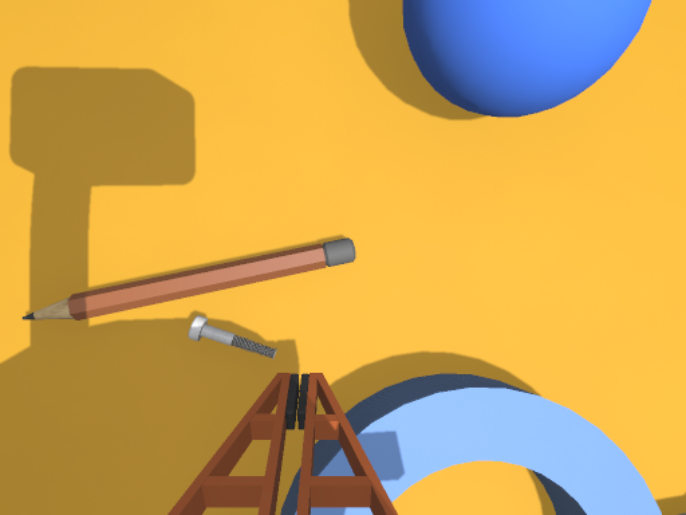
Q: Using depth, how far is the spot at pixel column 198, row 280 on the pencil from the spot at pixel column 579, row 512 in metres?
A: It comes to 0.133 metres.
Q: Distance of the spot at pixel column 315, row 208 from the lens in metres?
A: Close to 0.146 metres.
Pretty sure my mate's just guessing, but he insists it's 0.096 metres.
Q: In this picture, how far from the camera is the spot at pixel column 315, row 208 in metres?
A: That's 0.146 metres.
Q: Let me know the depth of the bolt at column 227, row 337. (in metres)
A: 0.133 metres from the camera.
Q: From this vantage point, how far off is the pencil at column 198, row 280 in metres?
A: 0.132 metres, roughly.
